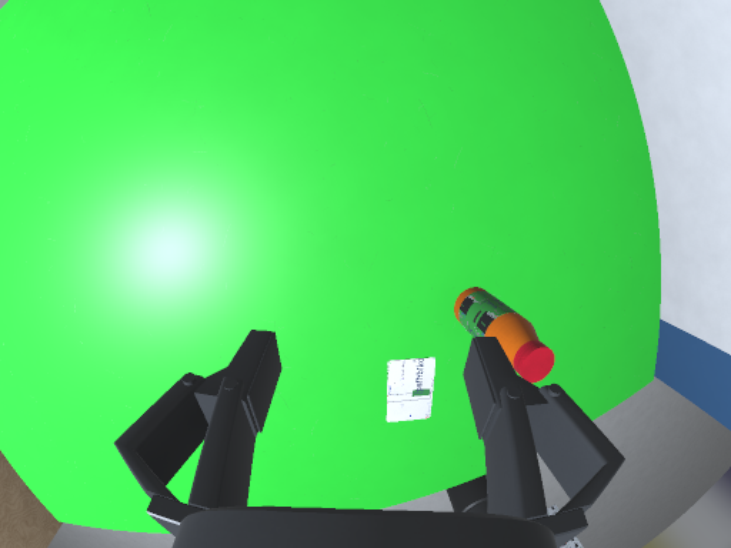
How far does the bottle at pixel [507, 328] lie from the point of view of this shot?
roughly 248 mm
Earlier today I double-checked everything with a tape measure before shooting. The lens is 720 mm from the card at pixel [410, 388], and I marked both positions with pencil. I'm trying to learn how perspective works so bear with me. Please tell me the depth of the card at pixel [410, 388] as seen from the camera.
720 mm
